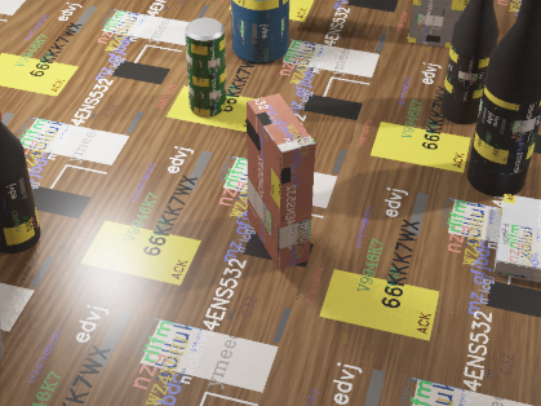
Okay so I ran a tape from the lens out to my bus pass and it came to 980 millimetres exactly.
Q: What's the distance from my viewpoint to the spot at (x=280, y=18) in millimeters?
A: Approx. 1416 millimetres
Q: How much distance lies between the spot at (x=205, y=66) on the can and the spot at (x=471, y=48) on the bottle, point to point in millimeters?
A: Approx. 354 millimetres
